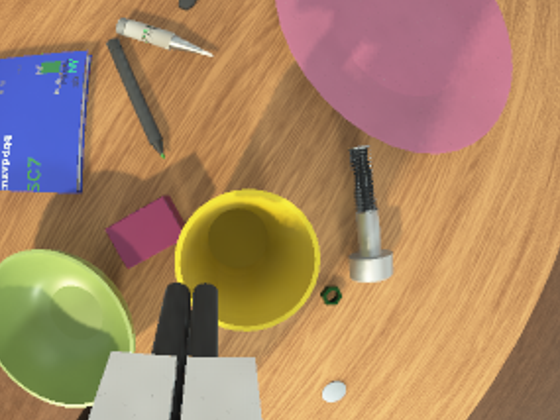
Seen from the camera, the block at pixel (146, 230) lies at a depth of 24.5 cm.
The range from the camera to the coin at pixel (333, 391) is 31.3 cm.
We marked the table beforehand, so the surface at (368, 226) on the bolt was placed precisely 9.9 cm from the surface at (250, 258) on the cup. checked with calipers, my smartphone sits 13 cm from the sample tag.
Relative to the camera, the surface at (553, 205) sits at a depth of 35.7 cm.
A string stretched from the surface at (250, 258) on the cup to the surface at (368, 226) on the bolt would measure 9.9 cm.
